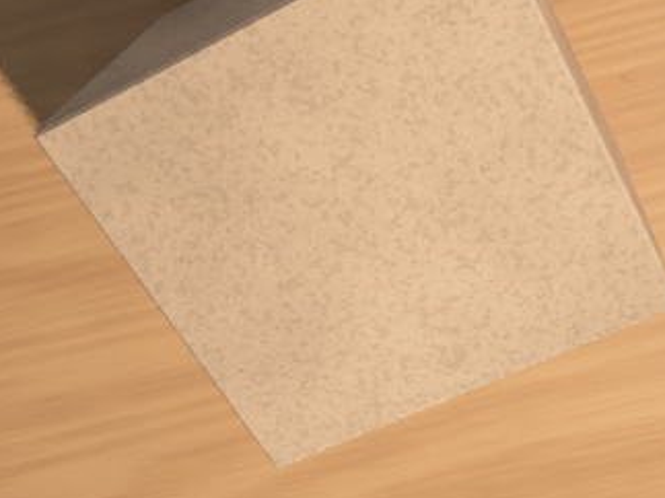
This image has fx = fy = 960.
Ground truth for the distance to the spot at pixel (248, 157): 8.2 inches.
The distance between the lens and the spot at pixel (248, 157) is 8.2 inches.
